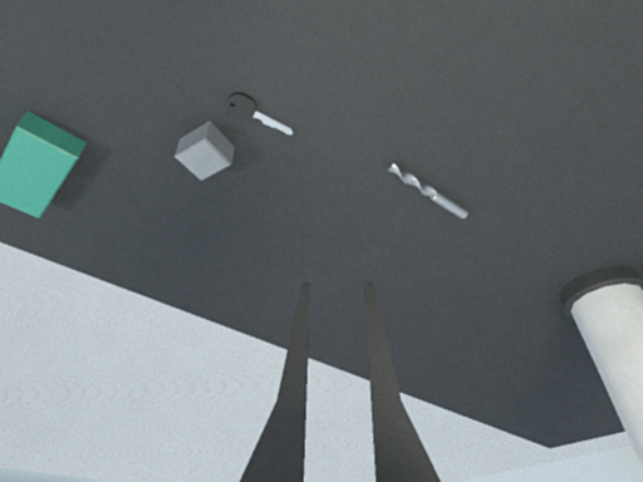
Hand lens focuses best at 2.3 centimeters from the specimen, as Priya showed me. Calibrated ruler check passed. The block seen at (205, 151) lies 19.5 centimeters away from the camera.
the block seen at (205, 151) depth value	19.5 centimeters.
